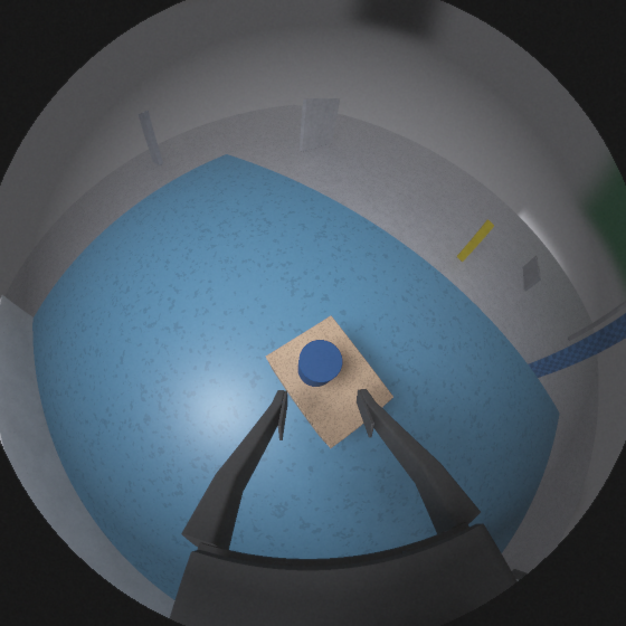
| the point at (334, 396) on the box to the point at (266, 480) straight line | 145 mm |
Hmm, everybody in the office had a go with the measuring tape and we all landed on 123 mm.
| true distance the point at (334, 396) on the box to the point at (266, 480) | 123 mm |
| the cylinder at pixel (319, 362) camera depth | 127 mm |
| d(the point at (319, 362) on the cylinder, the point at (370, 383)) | 55 mm |
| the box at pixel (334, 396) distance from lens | 148 mm |
